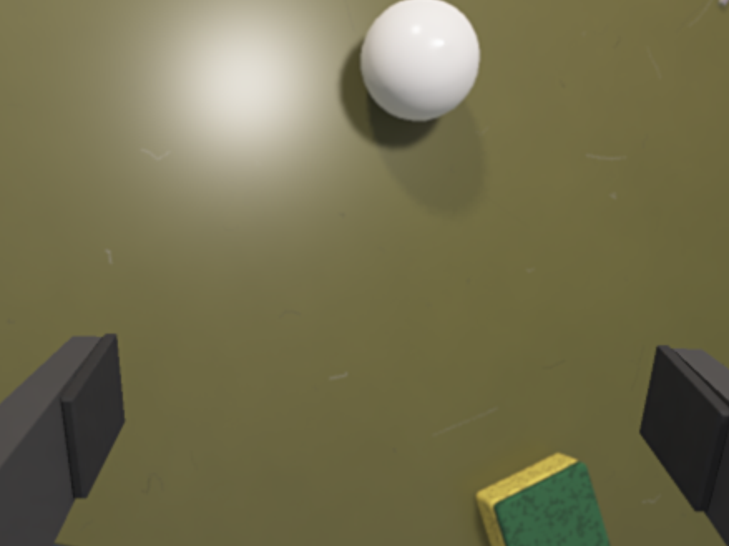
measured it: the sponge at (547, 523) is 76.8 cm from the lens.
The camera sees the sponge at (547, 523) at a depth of 76.8 cm.
